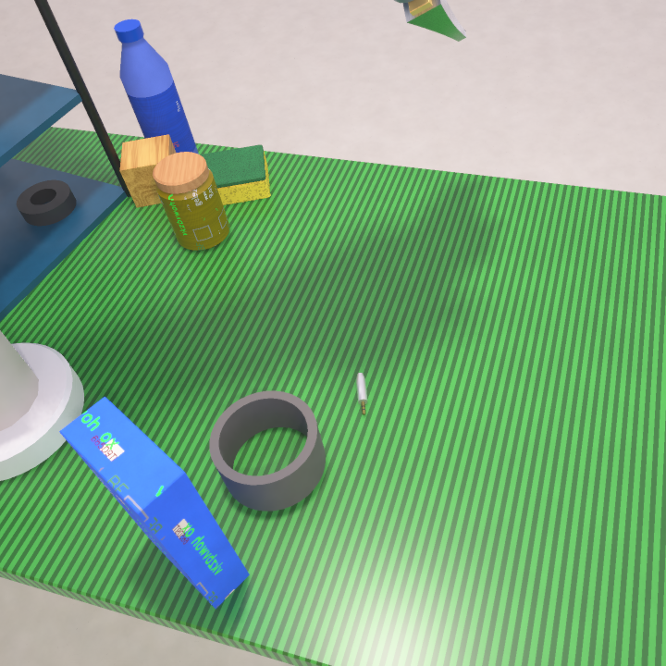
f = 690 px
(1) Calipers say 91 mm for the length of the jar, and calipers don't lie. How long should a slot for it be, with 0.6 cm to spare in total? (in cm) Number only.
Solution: 9.7
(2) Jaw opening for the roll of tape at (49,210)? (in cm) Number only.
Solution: 5.3
